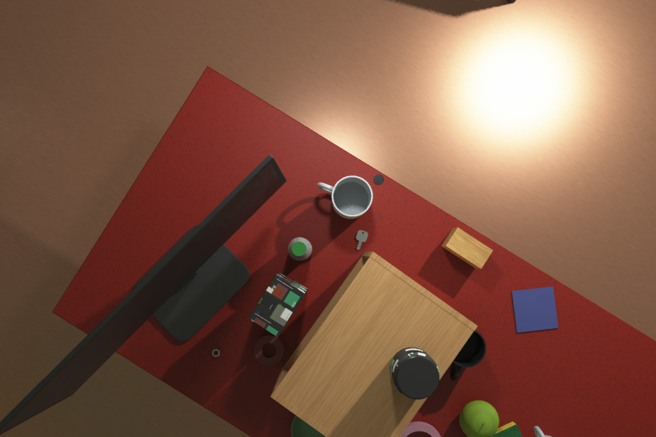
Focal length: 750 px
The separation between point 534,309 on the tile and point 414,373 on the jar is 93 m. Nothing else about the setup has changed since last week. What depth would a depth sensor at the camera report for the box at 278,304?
1.48 m
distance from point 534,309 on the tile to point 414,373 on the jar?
About 0.52 m, going by the photo. Is 93 m a typo?
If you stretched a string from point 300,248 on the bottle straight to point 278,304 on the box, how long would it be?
0.13 m
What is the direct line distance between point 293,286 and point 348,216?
0.2 m
